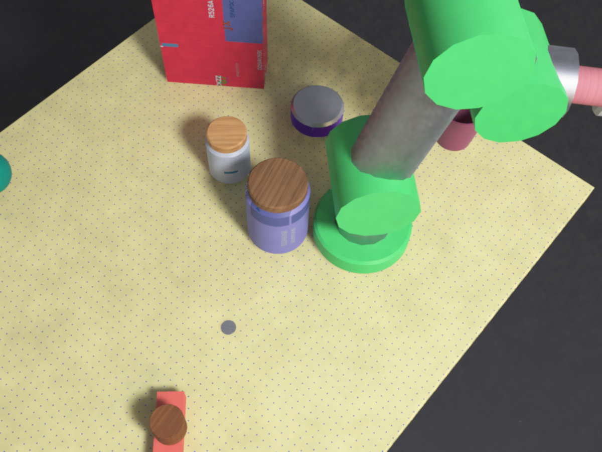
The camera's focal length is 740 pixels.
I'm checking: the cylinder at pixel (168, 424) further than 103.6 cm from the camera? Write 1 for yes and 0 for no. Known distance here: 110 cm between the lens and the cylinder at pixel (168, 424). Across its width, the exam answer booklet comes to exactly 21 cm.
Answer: 1
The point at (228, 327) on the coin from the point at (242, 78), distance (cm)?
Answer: 52.9 cm
